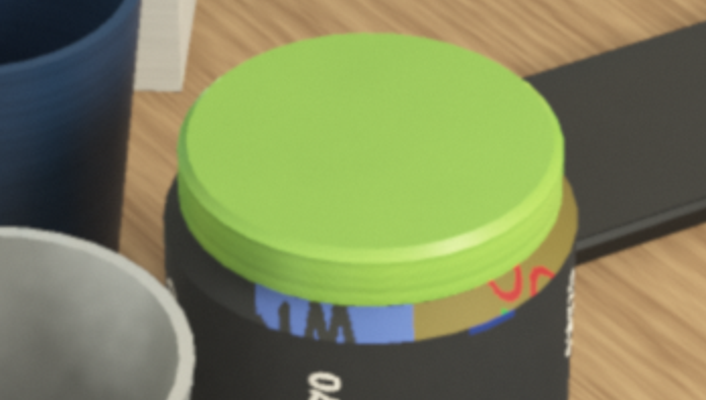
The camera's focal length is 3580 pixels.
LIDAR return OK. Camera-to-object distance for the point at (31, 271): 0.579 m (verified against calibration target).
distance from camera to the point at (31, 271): 0.579 m.
